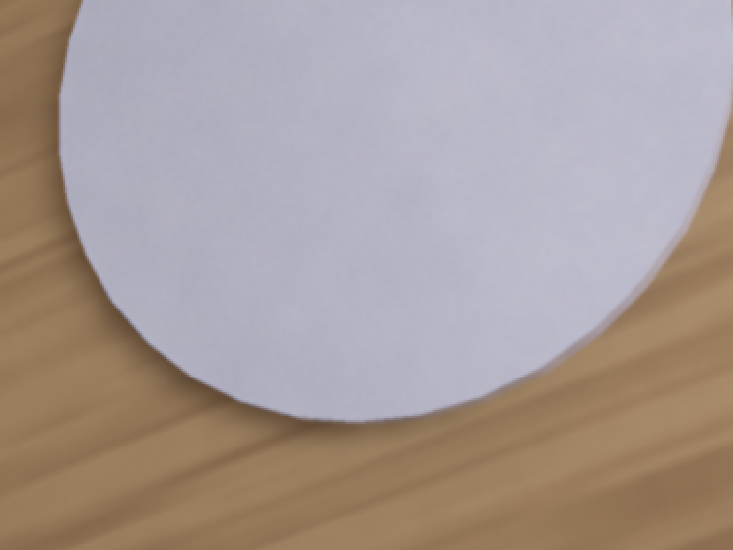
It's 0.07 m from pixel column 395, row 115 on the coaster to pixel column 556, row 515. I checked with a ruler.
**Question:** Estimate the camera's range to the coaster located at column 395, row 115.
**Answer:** 0.225 m

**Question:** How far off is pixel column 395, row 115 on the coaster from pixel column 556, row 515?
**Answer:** 0.07 m

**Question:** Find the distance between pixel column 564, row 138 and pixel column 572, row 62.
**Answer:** 0.013 m

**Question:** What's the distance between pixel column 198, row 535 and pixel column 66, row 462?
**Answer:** 0.029 m

